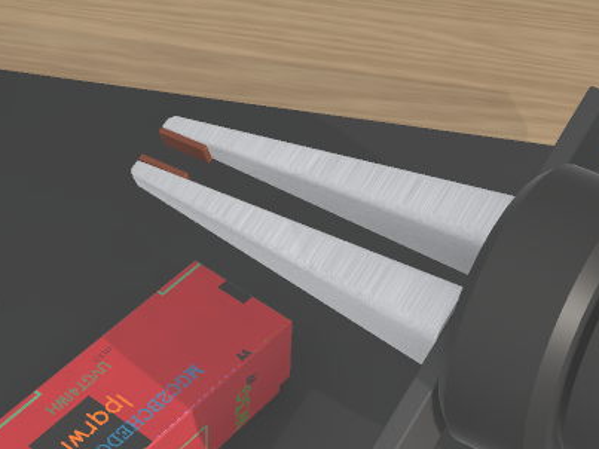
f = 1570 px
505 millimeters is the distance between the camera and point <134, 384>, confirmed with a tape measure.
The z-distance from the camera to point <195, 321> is 525 millimeters.
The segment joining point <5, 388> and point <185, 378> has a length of 75 millimeters.
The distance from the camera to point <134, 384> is 505 millimeters.
